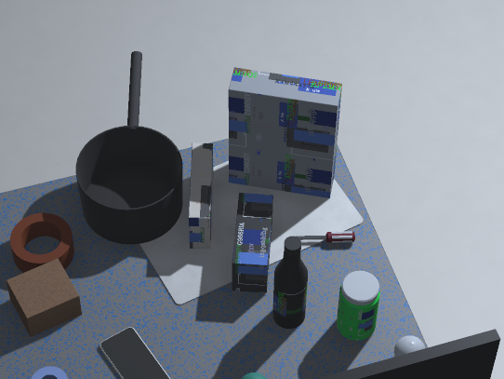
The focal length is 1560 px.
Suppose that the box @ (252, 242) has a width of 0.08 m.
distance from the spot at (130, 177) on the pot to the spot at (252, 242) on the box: 0.41 m
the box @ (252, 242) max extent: 0.22 m
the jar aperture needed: 0.09 m
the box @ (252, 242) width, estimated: 0.08 m
